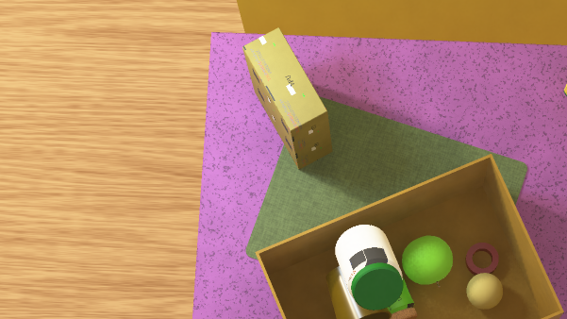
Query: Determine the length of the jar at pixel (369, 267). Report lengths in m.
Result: 0.13
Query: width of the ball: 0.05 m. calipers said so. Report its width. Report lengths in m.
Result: 0.05
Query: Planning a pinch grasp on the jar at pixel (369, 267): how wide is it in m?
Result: 0.07
